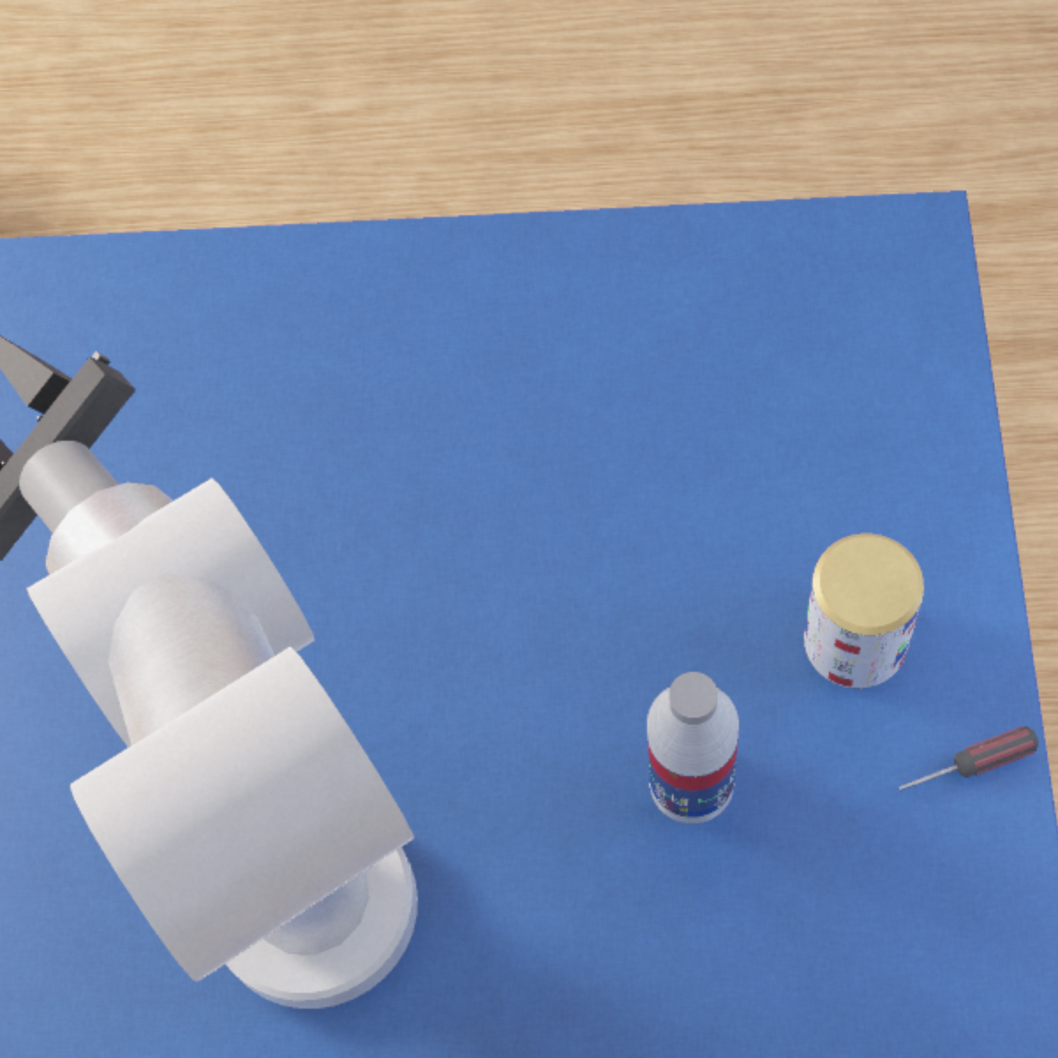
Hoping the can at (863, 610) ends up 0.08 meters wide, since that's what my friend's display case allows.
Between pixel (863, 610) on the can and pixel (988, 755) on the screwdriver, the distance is 0.15 meters.
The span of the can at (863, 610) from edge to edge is 0.07 meters.
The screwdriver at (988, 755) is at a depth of 1.35 meters.
